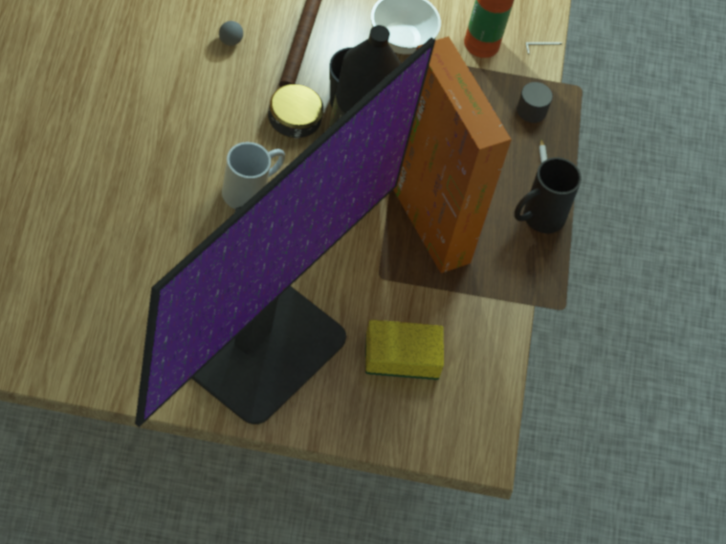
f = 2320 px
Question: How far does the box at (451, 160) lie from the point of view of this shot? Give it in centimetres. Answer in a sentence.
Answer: The distance between the lens and the box at (451, 160) is 335 centimetres.

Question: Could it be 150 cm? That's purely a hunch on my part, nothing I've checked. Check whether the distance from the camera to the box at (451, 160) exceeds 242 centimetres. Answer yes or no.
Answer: Yes

